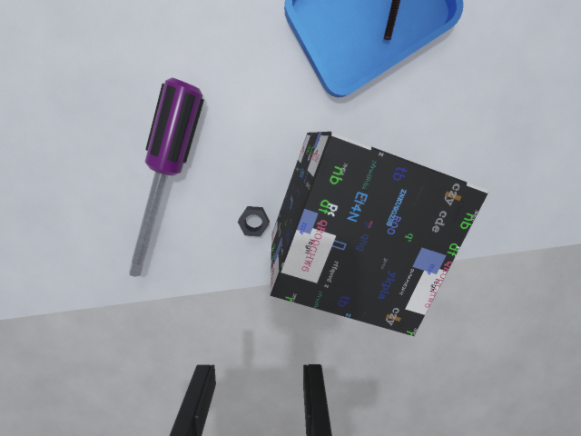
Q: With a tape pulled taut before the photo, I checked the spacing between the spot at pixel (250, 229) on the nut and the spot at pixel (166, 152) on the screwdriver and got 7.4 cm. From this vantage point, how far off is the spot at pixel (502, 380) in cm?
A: Depth: 27.2 cm.
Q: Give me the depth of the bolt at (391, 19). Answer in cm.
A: 18.2 cm.
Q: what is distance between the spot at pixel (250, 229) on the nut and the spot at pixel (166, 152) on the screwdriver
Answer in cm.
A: 7.4 cm, going by the figure you gave.
